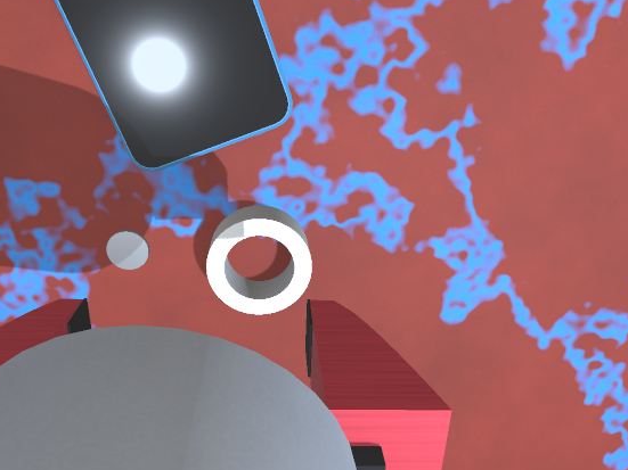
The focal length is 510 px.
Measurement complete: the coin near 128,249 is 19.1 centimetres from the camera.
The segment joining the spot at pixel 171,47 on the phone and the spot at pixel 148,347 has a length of 12.7 centimetres.
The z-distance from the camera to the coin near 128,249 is 19.1 centimetres.
